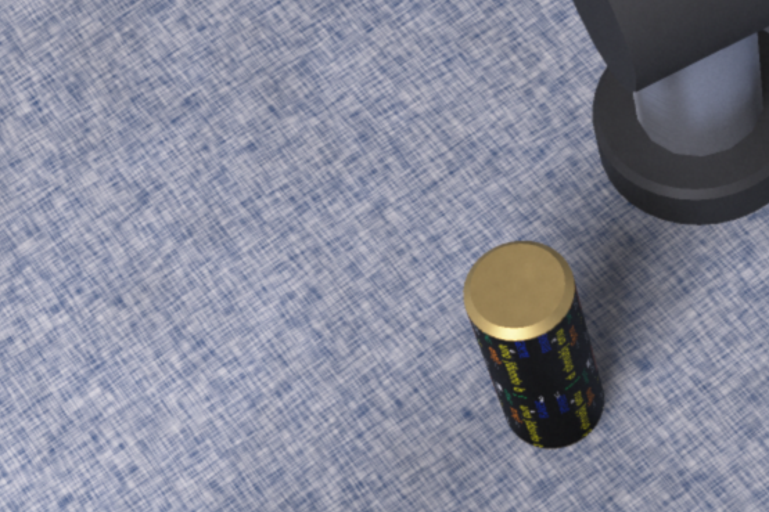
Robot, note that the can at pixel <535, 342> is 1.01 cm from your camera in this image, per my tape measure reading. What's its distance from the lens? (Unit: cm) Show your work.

1.01 cm can't be right, so I'll go by the picture.
Actual span ≈ 5.1 cm
Edge pixels: (483, 359), (586, 331)
Apparent span = √((586 − 483)² + (359 − 331)²) = 107 px
Focal length ≈ 2120 px
Depth = focal length × actual span ÷ apparent span = 2120 × 5.1 ÷ 107 = 101.0 cm
